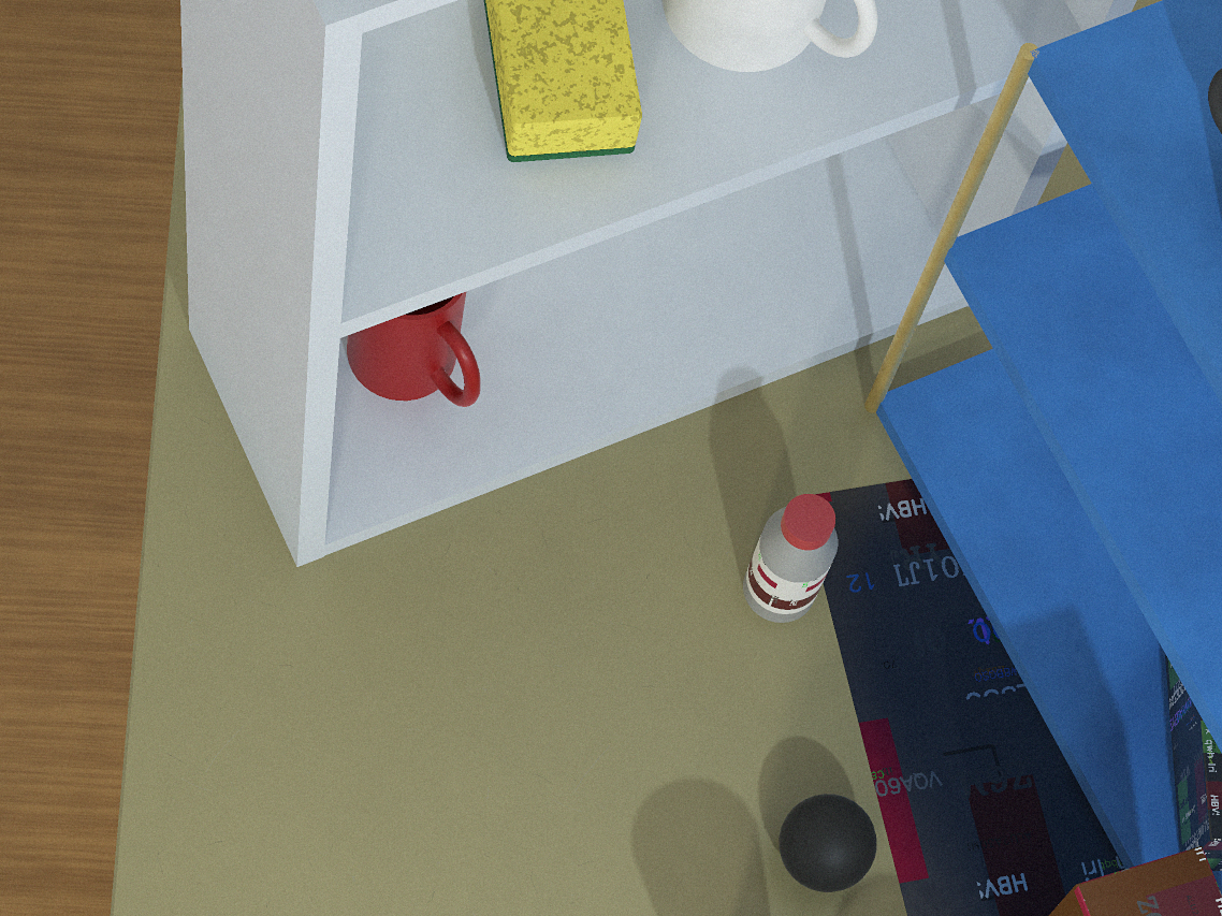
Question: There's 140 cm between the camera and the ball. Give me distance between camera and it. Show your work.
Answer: Depth = 140.0 cm (your figure)
Answer: 140.0 cm
